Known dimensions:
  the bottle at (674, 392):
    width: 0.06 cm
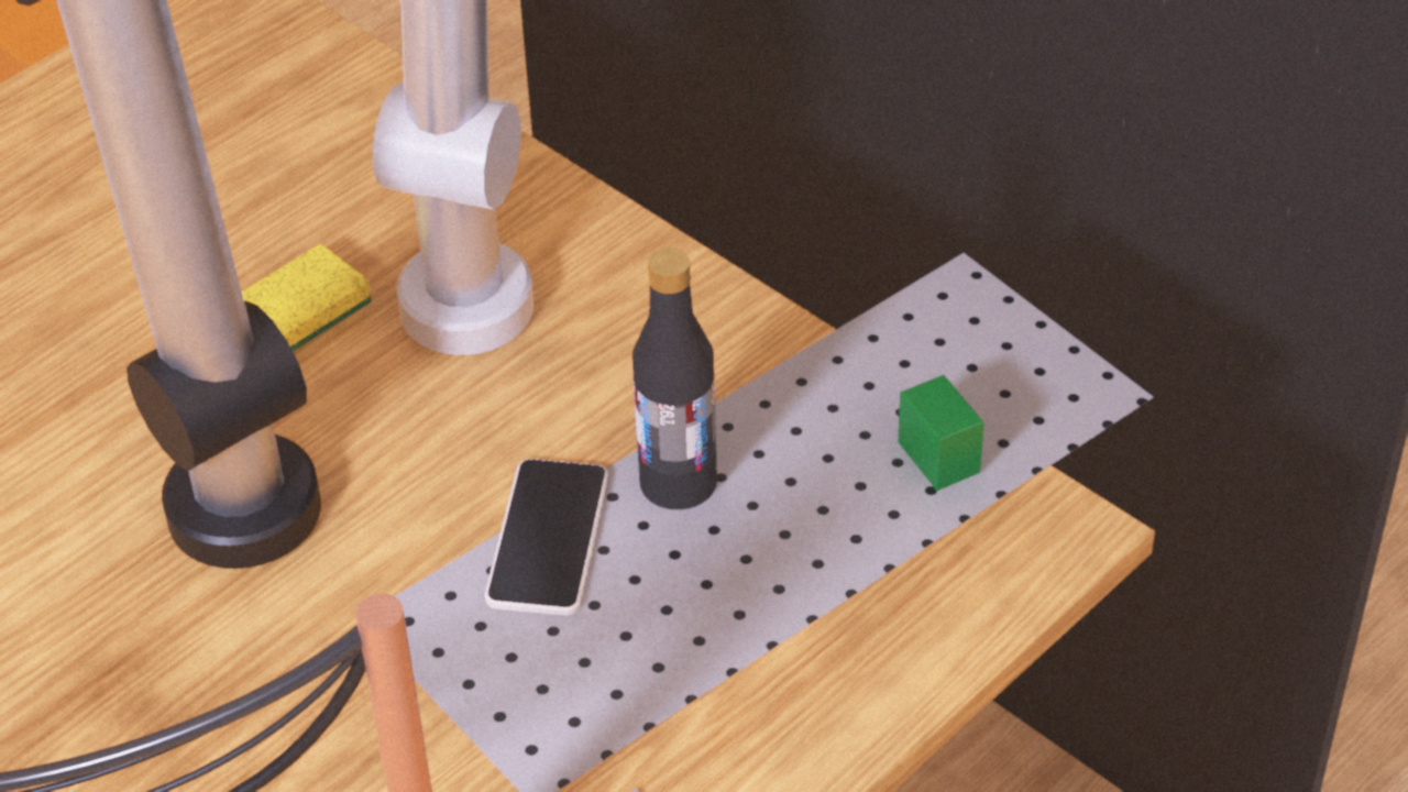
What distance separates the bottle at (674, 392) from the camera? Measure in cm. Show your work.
0.06 cm can't be right, so I'll go by the picture.
Real span ≈ 5.9 cm
Endpoints: (634, 380), (714, 377)
Span in the image = sqrt((714 - 634)^2 + (380 - 377)^2) = 80 px
Focal length ≈ 2690 px
Distance = focal length * real span / span in the image = 2690 * 5.9 / 80 = 198.4 cm
